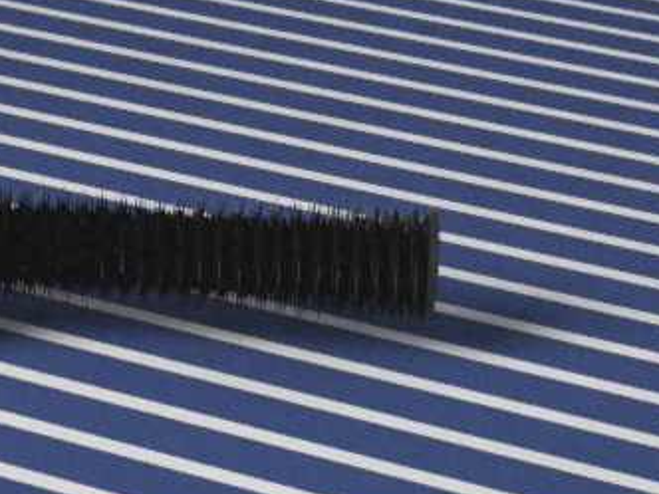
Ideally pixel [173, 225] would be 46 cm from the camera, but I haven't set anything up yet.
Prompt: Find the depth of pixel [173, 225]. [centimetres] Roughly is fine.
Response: 48 cm

